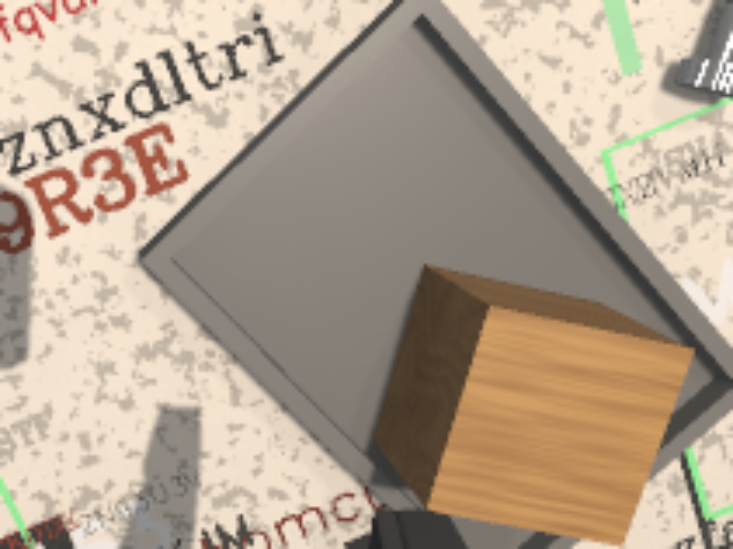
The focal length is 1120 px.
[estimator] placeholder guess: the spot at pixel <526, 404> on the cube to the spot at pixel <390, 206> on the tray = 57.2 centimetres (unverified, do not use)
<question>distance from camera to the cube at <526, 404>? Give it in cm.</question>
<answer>22 centimetres or so.</answer>
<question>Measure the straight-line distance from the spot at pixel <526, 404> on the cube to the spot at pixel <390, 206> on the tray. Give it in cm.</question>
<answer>Roughly 5.5 centimetres.</answer>
